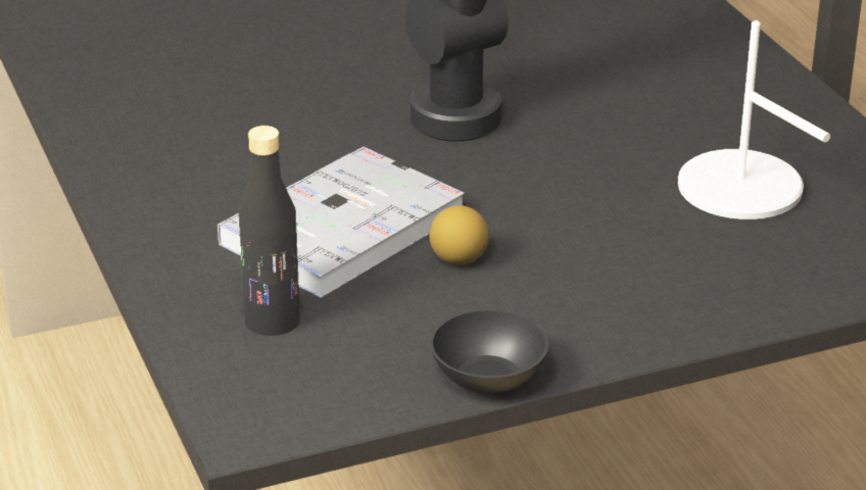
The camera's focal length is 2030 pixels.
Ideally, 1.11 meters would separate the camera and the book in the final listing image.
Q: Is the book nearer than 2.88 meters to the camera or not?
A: yep
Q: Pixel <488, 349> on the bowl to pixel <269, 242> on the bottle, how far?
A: 0.26 meters
